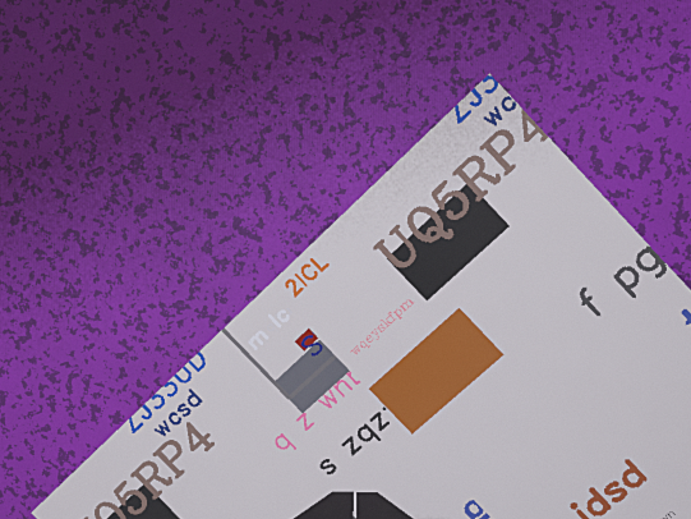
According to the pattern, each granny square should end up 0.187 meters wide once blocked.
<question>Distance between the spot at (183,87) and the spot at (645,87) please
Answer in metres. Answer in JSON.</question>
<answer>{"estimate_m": 0.138}</answer>
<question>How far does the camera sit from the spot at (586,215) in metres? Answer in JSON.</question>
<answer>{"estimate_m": 0.172}</answer>
